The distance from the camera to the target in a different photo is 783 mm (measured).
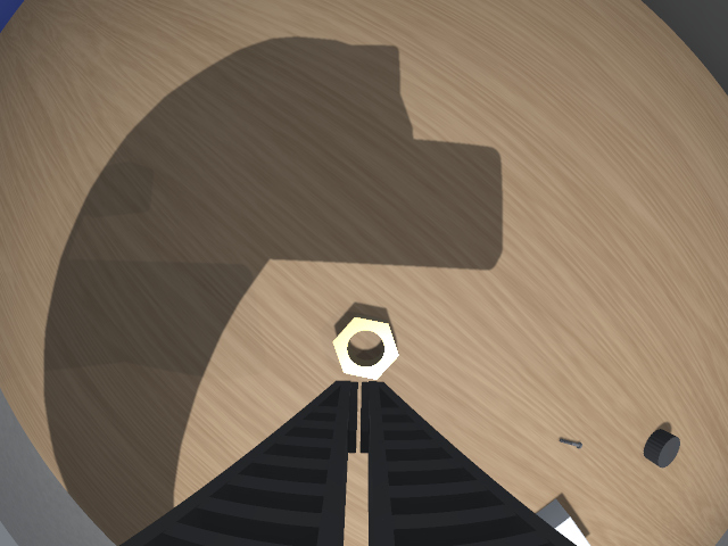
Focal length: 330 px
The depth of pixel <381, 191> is 238 mm.
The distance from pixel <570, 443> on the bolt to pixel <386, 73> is 345 mm.
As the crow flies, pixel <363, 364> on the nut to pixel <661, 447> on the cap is 299 mm.
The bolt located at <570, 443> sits 219 mm from the camera.
